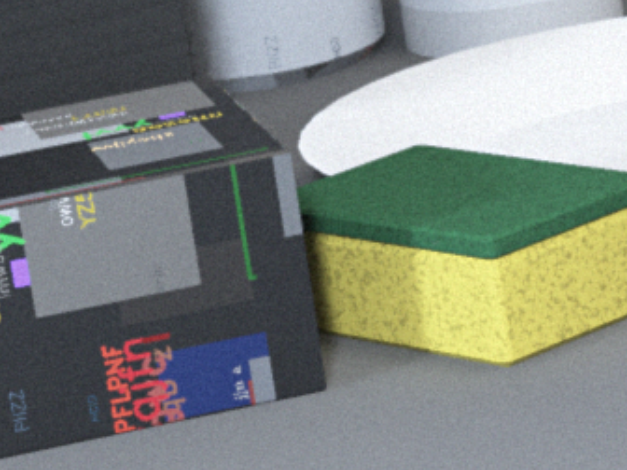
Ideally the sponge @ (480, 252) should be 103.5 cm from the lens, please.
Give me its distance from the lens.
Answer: 109 cm.
